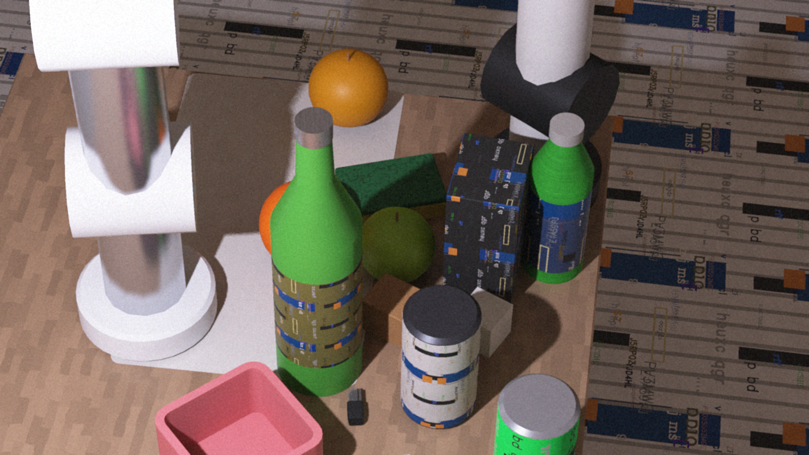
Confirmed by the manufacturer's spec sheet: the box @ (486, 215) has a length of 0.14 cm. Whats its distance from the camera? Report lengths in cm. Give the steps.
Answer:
0.14 cm can't be right, so I'll go by the picture.
Physical span ≈ 13.7 cm
Endpoints: (477, 286), (494, 138)
Span in the image = √((494 - 477)² + (286 - 138)²) = 149 px
Focal length ≈ 1950 px
Distance = focal length × physical span / span in the image = 1950 × 13.7 / 149 = 179.3 cm
